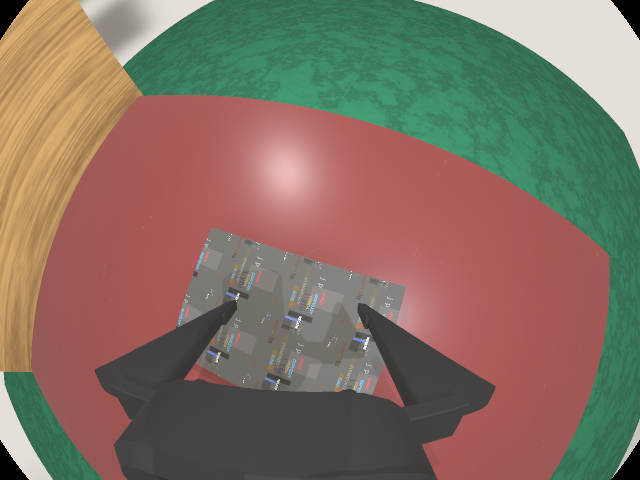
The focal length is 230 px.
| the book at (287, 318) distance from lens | 19.3cm |
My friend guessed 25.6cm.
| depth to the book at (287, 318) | 19.3cm |
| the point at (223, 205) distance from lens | 26.3cm |
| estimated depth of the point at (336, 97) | 129.3cm |
